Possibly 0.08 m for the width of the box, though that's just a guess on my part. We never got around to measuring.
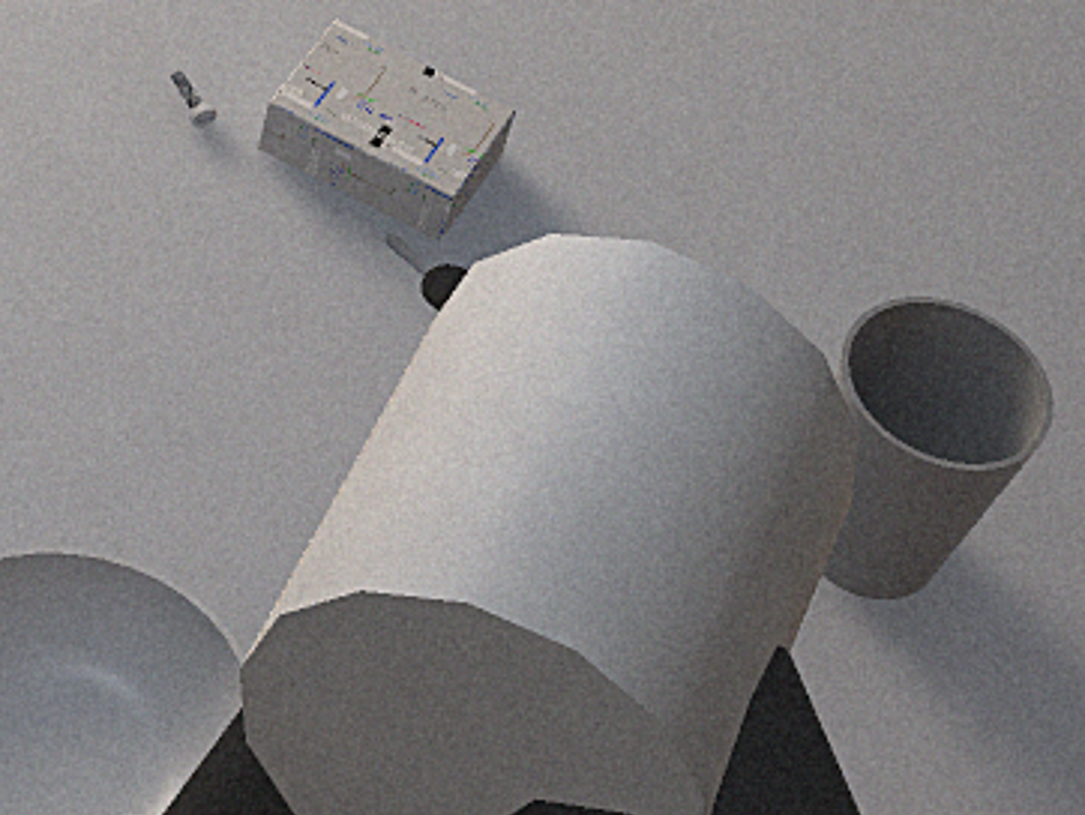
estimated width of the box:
0.09 m.
